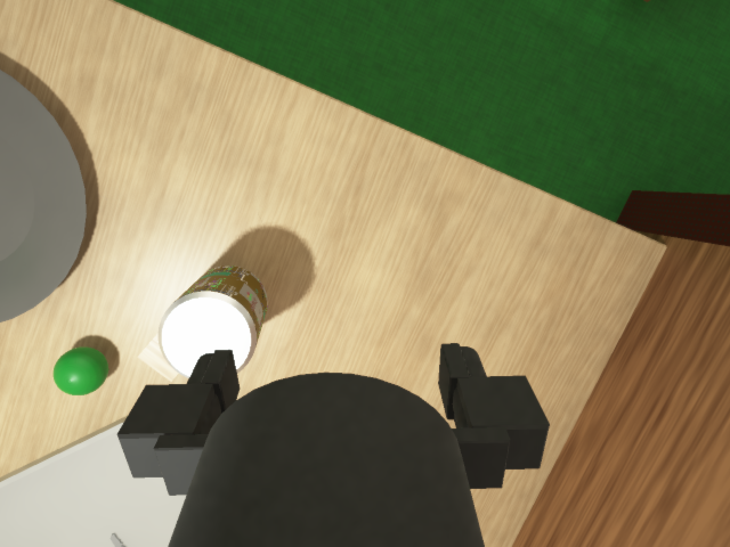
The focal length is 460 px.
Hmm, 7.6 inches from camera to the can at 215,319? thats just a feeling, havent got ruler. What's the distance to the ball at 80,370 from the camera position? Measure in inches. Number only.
16.2
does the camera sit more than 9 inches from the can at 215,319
Yes
